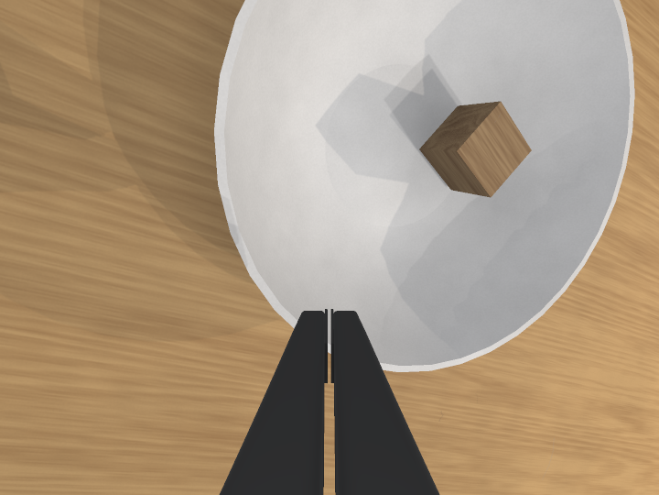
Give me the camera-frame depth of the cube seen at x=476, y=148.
182 mm
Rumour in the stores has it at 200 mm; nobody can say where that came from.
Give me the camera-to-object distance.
182 mm
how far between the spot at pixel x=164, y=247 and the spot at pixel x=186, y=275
16 mm
